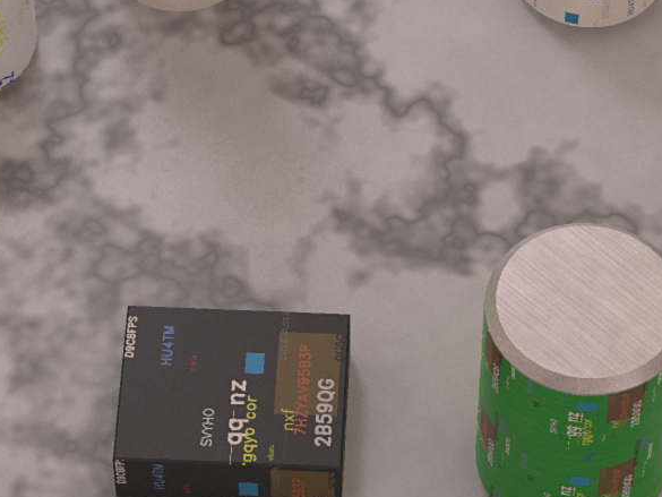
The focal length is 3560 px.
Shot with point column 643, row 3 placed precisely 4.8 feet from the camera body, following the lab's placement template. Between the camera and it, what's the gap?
4.8 feet
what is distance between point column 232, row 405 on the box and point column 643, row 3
about 0.9 feet
